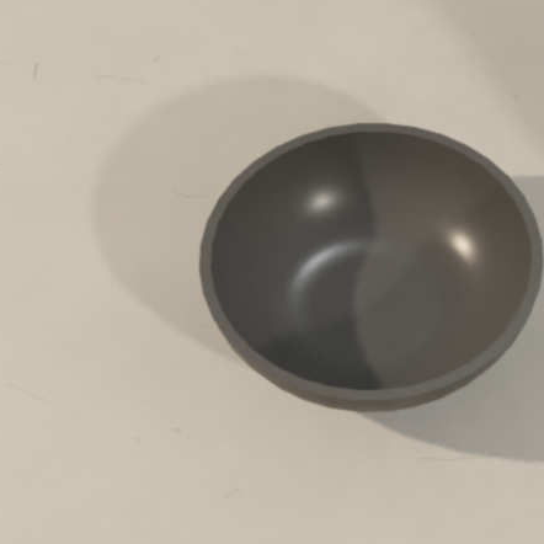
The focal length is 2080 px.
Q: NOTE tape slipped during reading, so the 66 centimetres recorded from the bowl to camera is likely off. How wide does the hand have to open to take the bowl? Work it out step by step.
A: Distance ≈ 54.1 cm
Endpoints: (200, 267), (542, 267)
Size in pixels = 542 − 200 = 342 px
True size = distance × size in pixels ÷ focal length = 54.1 × 342 ÷ 2080 = 8.9 cm
